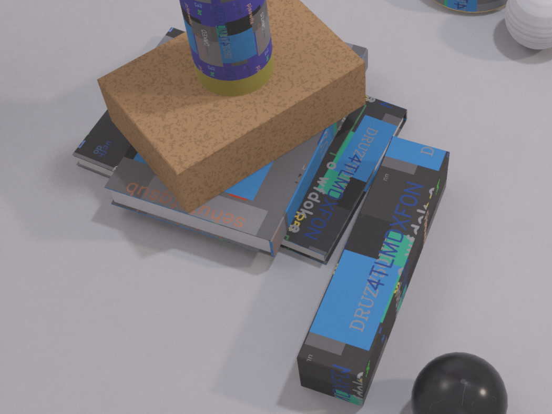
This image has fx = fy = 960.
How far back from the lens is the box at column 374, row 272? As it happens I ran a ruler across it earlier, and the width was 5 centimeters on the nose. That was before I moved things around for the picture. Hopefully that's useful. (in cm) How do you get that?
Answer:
Real span ≈ 5.0 cm, as given
Edge pixels: (340, 255), (409, 282)
Span in the image = √((409 − 340)² + (282 − 255)²) = 74 px
Depth = focal length × real span ÷ span in the image = 960 × 5.0 ÷ 74 = 64.9 cm
